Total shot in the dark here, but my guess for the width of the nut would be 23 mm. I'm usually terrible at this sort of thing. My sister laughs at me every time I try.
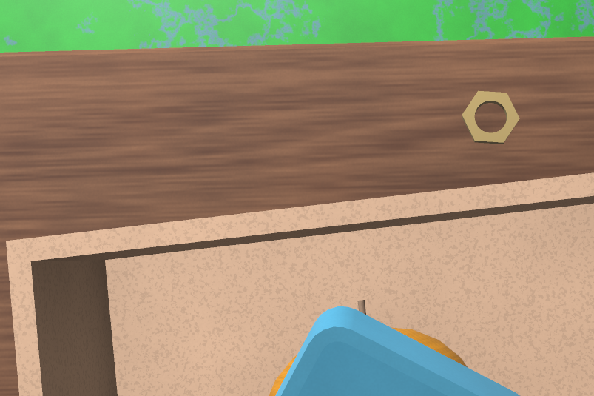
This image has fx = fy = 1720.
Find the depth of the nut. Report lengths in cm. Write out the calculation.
True size ~ 1.9 cm
Opposite edges: (470, 103), (511, 131)
Size in pixels = sqrt((511 - 470)**2 + (131 - 103)**2) = 50 px
Distance from the camera = focal length * true size / size in pixels = 1720 * 1.9 / 50 = 65.4 cm
